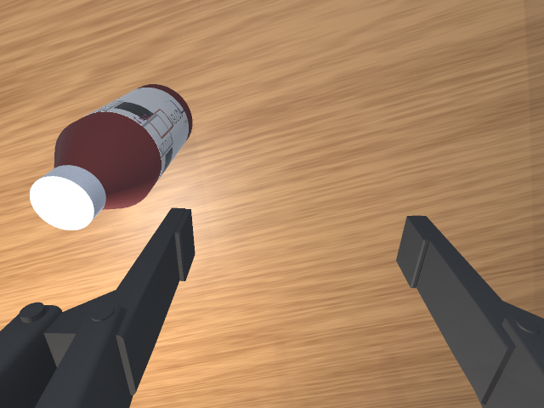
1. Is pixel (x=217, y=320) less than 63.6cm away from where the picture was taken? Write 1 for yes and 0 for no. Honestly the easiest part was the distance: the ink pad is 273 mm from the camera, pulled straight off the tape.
1.
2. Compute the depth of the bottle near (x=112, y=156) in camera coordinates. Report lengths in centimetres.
18.2
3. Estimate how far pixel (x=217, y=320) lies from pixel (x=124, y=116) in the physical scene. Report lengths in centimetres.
29.1
